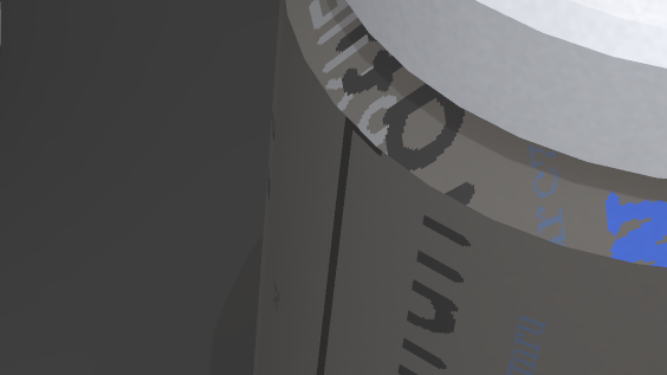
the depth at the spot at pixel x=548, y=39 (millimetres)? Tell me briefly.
Roughly 132mm from the viewpoint.
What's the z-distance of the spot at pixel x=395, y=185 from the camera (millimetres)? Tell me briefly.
It's roughly 148mm from the lens.
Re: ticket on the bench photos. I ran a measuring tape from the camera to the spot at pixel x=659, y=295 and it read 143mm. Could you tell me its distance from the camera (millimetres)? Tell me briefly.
It's 143mm.
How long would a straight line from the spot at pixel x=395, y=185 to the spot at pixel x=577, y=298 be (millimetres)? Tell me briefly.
It comes to 17mm.
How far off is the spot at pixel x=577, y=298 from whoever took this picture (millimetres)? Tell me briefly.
145mm from the camera.
